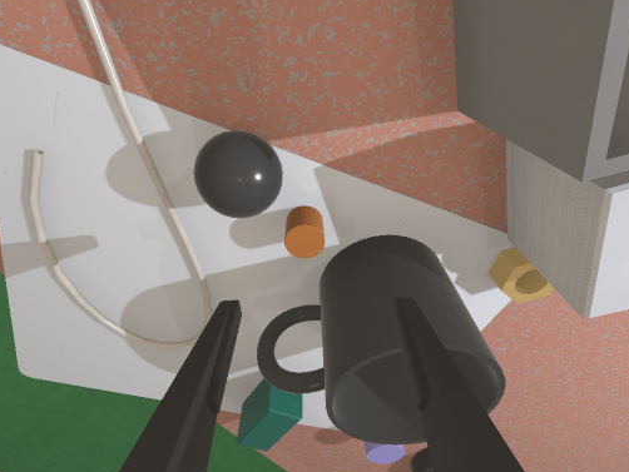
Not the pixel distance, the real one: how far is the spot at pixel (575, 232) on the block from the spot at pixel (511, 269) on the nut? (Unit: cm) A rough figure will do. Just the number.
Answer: 7
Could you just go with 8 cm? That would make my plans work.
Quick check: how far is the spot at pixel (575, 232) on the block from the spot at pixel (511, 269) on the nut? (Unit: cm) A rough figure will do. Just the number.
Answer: 7
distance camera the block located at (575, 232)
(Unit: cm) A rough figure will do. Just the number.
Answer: 13
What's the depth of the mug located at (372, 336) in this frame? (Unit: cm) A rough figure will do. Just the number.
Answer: 14
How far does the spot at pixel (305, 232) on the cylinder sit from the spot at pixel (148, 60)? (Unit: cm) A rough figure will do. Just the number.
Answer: 10
